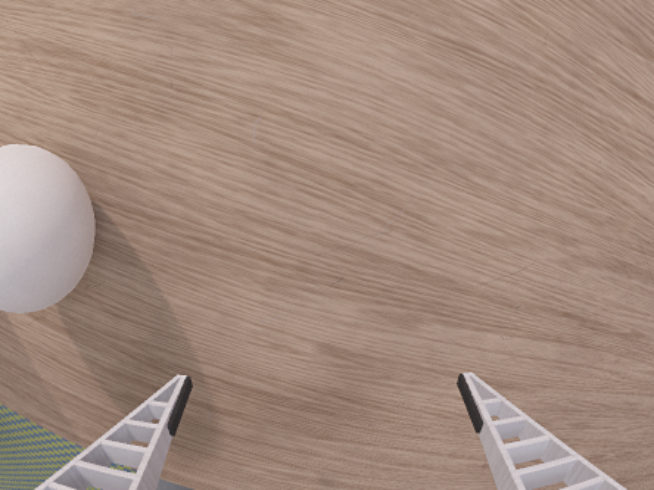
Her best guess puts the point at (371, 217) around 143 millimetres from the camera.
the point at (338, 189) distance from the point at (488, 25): 96 millimetres
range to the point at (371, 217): 173 millimetres
